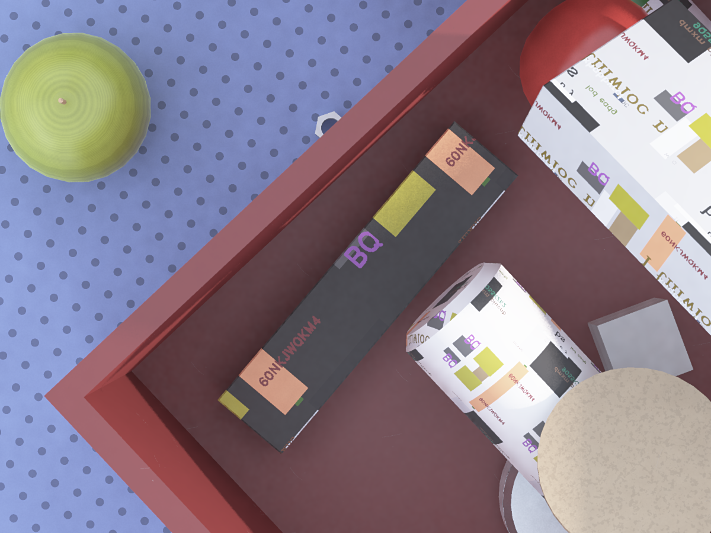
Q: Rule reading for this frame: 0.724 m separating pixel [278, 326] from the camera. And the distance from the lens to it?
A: 0.724 m
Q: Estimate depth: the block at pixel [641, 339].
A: 0.694 m
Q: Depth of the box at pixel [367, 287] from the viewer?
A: 0.694 m
